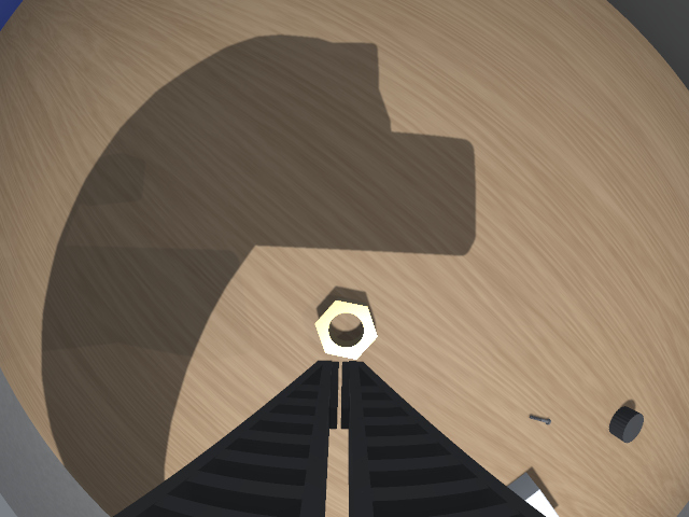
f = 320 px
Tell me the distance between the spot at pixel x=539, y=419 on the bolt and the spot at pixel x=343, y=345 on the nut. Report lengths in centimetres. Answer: 19.2cm
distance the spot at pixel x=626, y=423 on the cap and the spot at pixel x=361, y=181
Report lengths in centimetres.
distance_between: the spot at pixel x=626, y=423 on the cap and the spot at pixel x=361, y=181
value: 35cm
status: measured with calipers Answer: 35cm
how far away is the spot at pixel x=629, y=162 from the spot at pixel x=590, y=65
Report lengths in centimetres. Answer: 11.7cm
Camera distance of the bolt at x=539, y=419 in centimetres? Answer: 21.9cm
